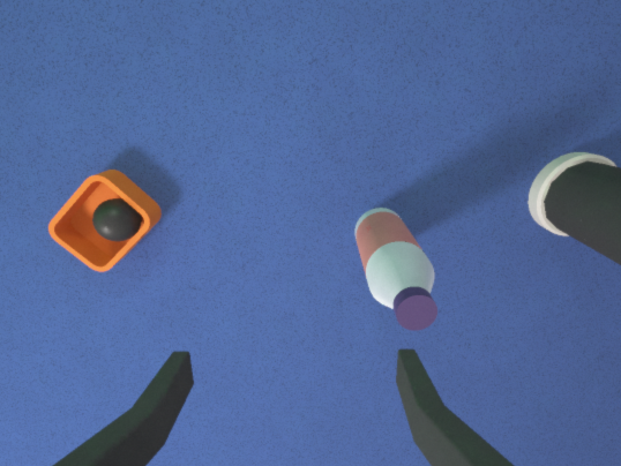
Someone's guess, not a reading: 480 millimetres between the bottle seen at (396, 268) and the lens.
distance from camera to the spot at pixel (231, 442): 545 millimetres
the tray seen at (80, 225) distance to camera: 426 millimetres
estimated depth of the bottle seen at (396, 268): 291 millimetres
